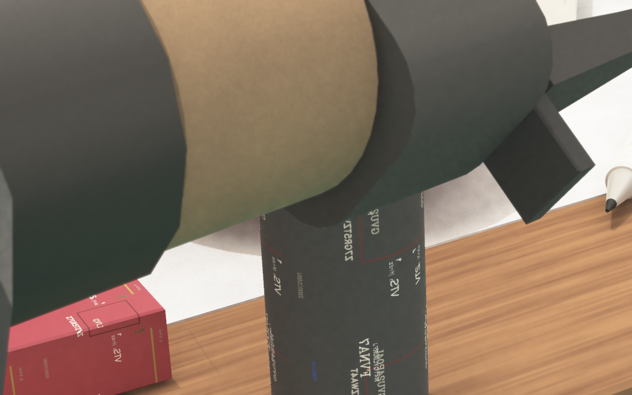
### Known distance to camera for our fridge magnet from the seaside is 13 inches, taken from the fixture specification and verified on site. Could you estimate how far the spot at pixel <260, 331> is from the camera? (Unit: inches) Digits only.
24.5

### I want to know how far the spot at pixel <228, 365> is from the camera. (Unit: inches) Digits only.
23.6

